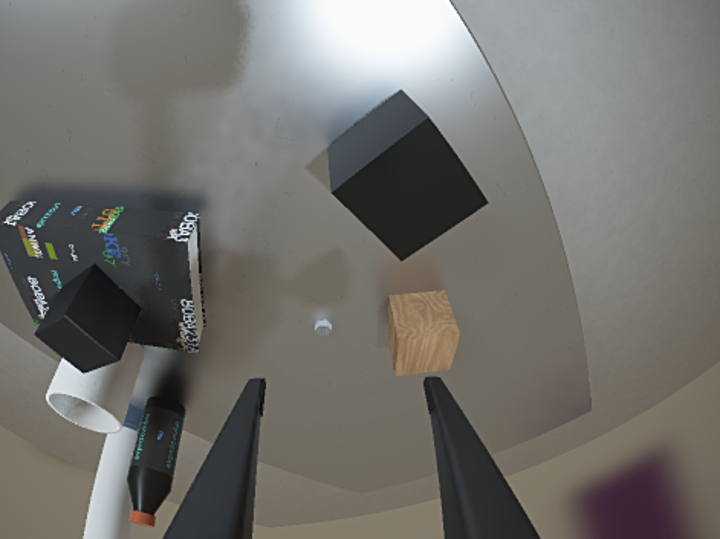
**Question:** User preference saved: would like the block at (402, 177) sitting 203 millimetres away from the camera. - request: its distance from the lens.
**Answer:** 164 millimetres.

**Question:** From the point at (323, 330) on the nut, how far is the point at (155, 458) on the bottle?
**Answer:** 252 millimetres.

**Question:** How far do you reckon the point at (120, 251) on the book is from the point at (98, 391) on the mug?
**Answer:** 140 millimetres.

